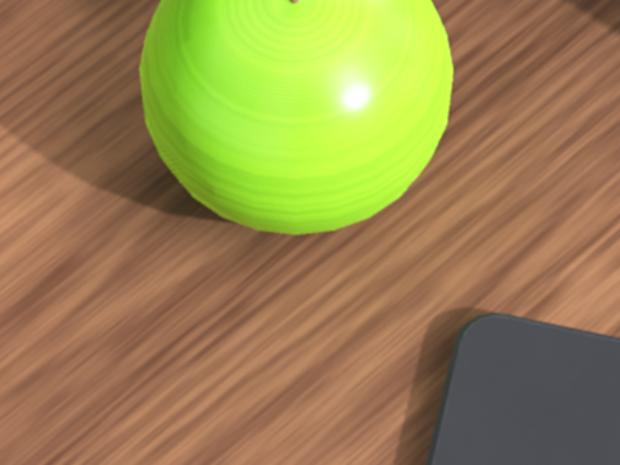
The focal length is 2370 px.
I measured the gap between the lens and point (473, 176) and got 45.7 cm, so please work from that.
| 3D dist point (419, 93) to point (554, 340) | 5.3 cm |
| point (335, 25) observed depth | 41.2 cm |
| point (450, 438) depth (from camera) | 42.5 cm |
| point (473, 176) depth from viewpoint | 45.7 cm |
